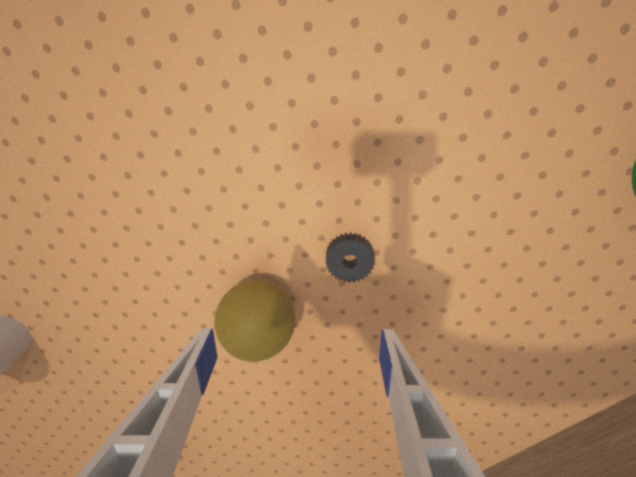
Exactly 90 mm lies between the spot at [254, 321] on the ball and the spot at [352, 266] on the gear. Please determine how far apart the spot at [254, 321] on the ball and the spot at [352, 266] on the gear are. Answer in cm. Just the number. 9
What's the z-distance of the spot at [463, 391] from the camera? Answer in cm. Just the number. 35.1
